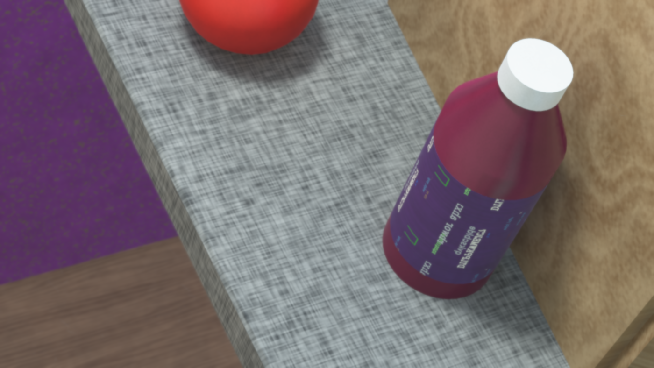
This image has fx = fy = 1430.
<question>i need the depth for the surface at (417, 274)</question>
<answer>709 millimeters</answer>
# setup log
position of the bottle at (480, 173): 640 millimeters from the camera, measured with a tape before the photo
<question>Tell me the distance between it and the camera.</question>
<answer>640 millimeters</answer>
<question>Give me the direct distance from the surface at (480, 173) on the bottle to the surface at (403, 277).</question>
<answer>99 millimeters</answer>
